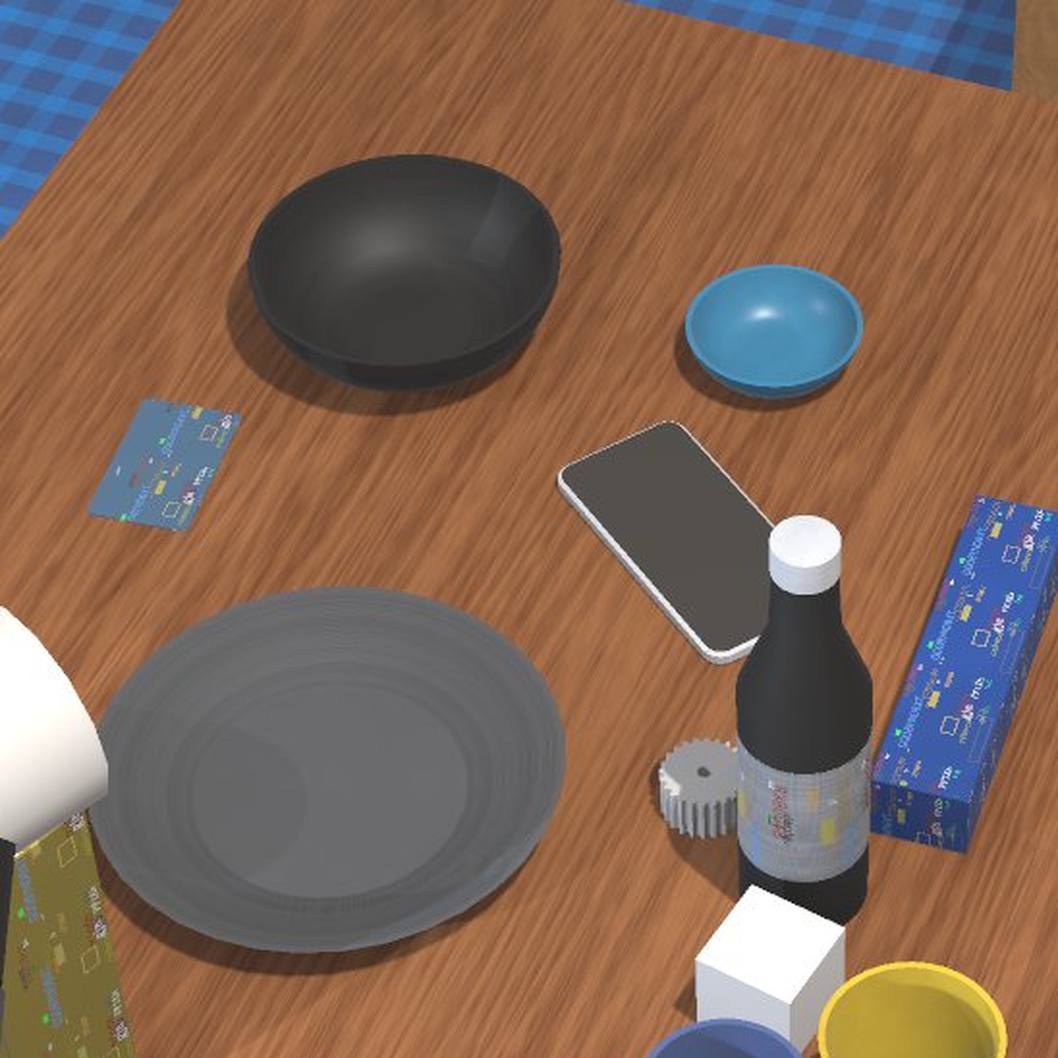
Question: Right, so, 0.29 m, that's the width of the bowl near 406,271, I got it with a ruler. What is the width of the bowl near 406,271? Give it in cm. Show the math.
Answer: Real span ≈ 29.0 cm (your figure)
So the width is 29.0 cm.
